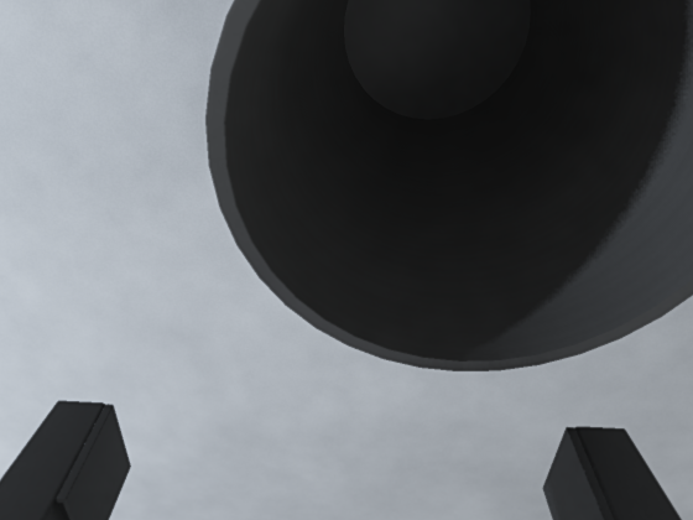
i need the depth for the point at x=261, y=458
31 centimetres
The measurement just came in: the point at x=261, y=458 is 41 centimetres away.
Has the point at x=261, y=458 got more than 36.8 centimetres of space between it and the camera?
yes
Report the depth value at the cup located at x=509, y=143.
20.9 centimetres
